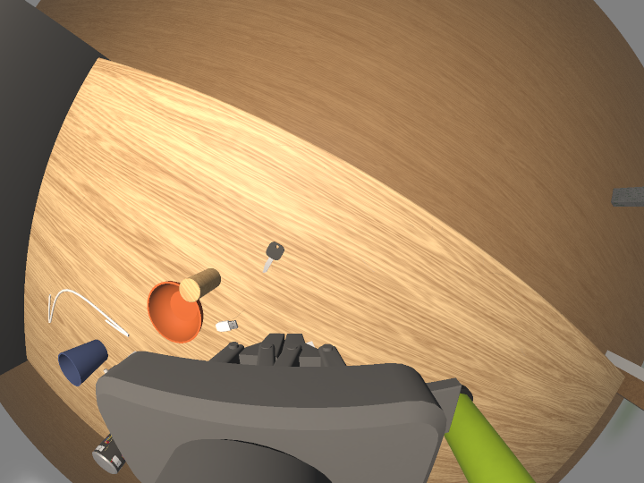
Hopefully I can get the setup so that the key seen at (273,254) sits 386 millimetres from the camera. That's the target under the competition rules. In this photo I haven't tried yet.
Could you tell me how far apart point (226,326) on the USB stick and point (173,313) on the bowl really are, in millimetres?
95 millimetres
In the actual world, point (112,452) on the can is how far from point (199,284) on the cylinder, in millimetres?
525 millimetres
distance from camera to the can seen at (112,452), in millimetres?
319 millimetres
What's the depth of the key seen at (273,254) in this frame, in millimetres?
362 millimetres
